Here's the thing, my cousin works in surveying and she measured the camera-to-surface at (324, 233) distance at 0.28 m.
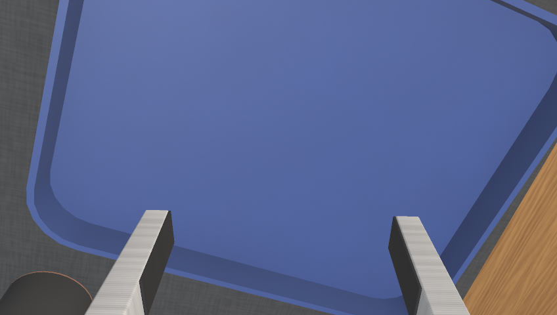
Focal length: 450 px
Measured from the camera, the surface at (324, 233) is 0.28 m away.
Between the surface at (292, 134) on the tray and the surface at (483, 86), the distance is 0.107 m.
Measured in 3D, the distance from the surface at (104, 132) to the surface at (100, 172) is 0.025 m.
